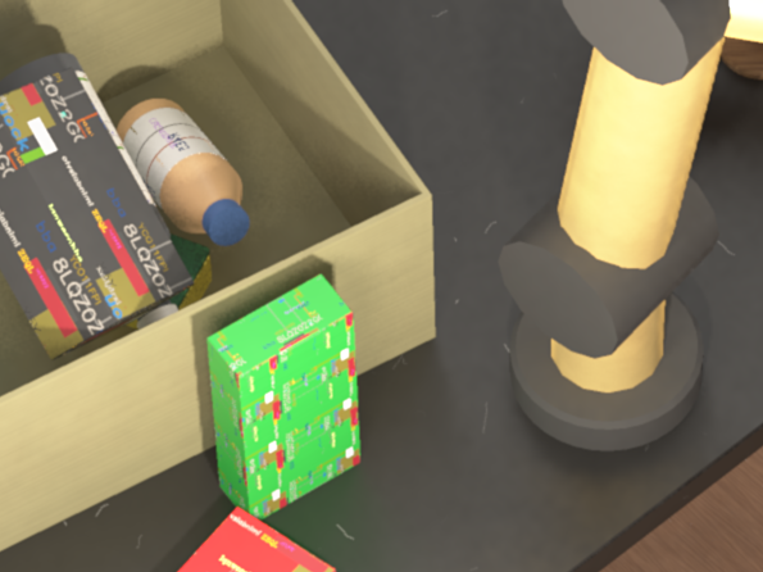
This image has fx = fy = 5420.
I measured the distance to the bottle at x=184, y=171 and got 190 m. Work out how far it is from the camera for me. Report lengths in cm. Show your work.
190 m can't be right, so I'll go by the picture.
Physical size: about 5.4 cm
Opposite edges: (155, 199), (215, 149)
Size in the image = sqrt((215 - 155)^2 + (199 - 149)^2) = 78 px
Depth = focal length * physical size / size in the image = 5420 * 5.4 / 78 = 375.2 cm
